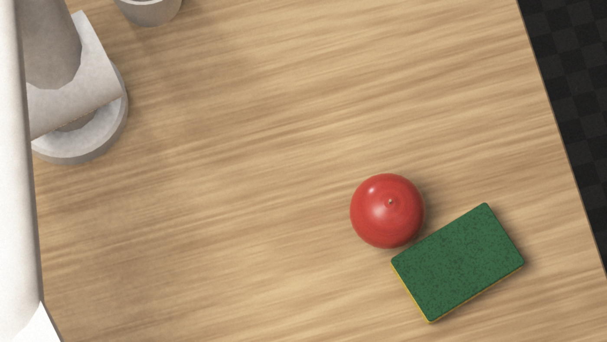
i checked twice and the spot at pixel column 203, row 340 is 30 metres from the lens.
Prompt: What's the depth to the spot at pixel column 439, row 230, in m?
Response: 1.64 metres

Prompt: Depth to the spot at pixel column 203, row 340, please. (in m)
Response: About 1.64 metres, going by the photo. Is 30 metres a typo?

